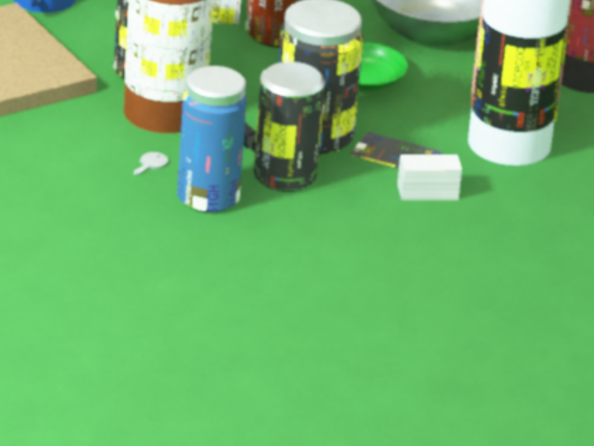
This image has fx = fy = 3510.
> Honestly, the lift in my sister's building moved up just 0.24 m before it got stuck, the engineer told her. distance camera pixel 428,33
about 3.87 m
